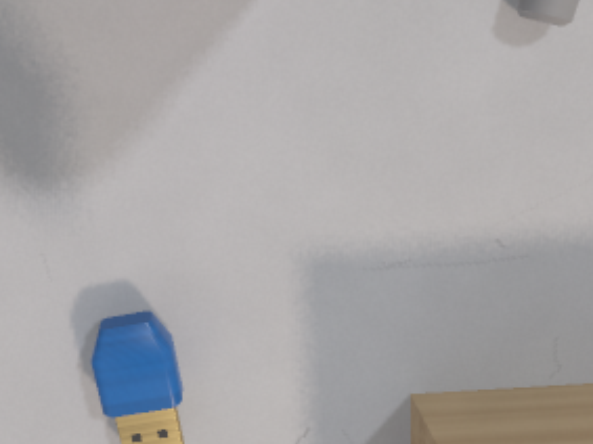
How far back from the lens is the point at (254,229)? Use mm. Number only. 167
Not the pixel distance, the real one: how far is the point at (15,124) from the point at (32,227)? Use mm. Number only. 20
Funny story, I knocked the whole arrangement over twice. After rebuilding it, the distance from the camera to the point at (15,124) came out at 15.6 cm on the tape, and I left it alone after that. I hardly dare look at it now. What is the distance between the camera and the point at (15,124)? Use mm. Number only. 156
